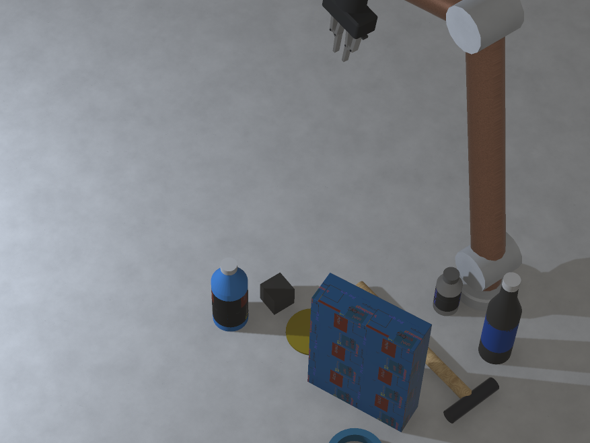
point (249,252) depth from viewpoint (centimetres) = 279
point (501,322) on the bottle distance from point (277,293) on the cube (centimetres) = 42
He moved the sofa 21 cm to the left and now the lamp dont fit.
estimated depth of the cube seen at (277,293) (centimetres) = 268
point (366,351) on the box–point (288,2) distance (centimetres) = 104
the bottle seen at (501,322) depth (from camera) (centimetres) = 254
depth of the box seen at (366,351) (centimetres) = 243
